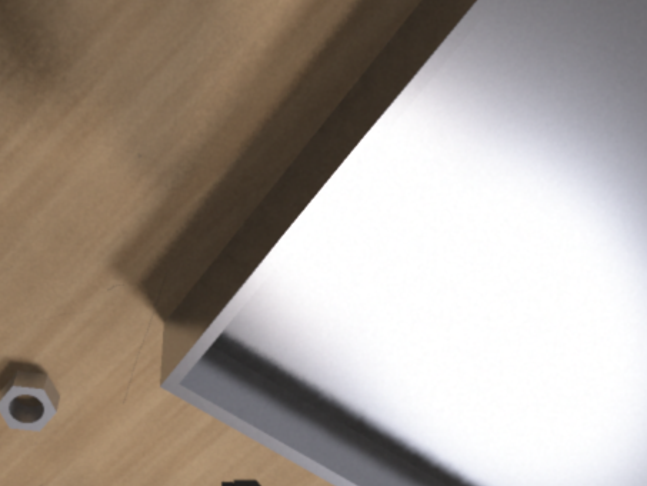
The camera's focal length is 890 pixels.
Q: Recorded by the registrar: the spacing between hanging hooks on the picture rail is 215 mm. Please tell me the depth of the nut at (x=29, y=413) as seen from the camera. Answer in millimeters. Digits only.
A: 221
